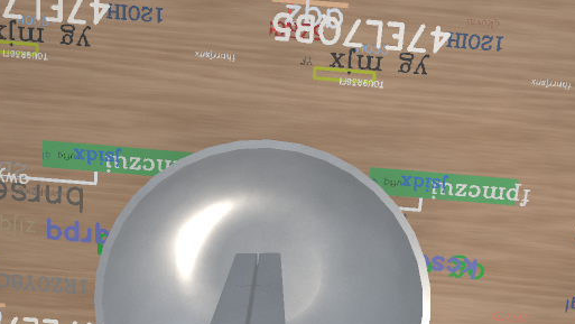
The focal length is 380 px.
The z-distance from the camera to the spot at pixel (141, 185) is 180 millimeters.
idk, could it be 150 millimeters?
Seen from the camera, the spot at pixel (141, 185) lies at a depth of 180 millimeters.
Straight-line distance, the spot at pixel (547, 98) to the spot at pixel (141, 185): 193 millimeters.
